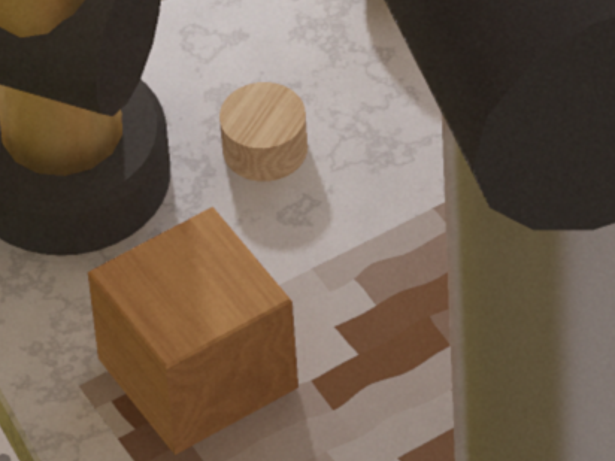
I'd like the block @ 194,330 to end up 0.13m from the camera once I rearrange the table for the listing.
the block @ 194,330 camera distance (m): 2.01
